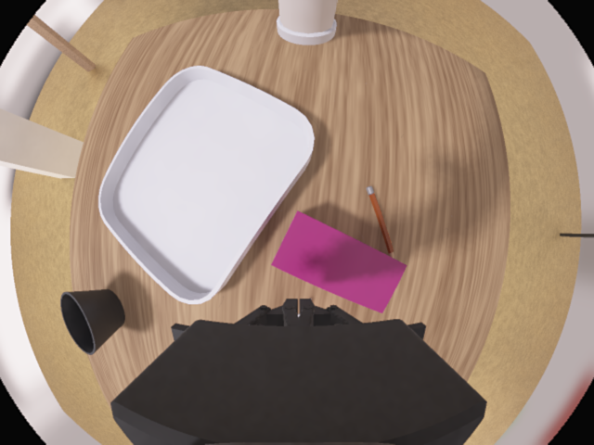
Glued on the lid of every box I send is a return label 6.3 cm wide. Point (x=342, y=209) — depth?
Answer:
Approximately 22 cm
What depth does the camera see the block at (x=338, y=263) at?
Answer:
Approximately 17.6 cm
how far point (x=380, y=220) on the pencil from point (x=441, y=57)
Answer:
Approximately 34.3 cm
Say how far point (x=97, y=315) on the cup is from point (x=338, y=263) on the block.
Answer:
Approximately 29.9 cm
